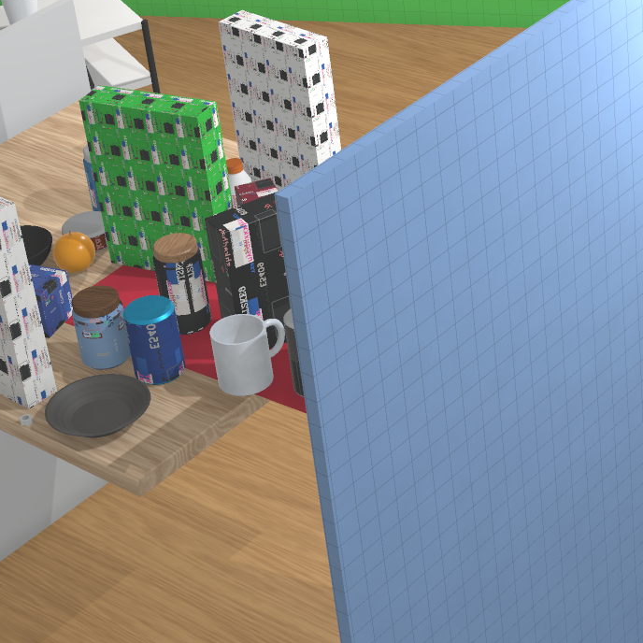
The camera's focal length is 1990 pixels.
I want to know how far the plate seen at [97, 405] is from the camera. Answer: 280 centimetres
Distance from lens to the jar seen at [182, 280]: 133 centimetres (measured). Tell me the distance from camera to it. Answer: 133 centimetres
